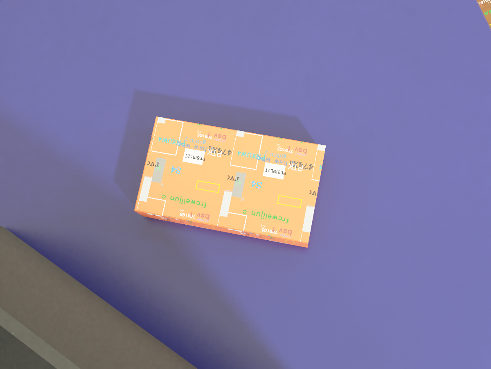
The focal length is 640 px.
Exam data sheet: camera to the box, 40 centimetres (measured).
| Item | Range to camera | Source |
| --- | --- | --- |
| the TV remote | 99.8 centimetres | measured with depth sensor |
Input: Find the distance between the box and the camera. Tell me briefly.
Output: 40 centimetres from the camera.
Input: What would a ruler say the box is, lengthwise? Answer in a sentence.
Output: It's 10.9 centimetres long.
